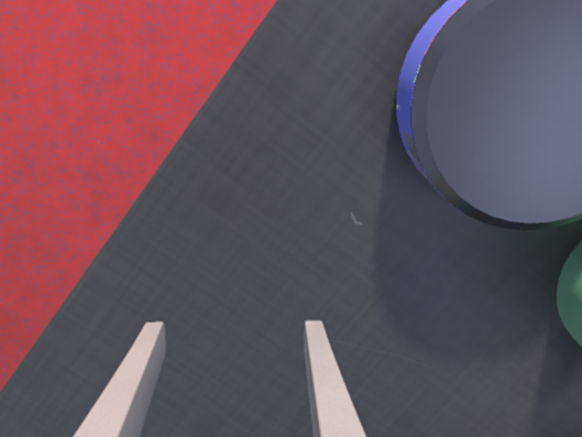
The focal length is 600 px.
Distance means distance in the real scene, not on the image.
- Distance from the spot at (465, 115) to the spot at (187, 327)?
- Around 5.6 inches.
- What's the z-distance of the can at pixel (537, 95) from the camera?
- Around 7.6 inches.
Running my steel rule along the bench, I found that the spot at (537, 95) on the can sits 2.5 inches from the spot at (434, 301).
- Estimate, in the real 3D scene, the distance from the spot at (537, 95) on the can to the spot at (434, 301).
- 2.5 inches.
